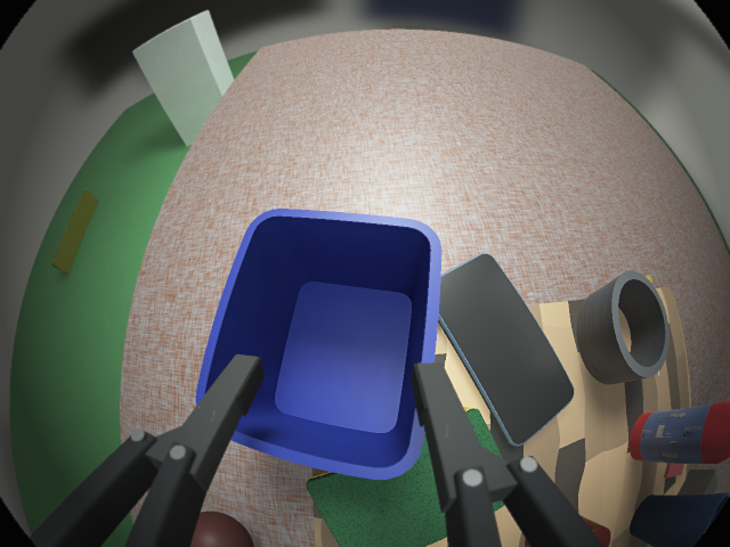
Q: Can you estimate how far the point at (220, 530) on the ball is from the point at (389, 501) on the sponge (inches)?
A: About 4.7 inches
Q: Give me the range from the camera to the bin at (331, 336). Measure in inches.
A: About 7.5 inches
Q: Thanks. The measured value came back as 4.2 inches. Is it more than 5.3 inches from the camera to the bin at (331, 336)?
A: Nope
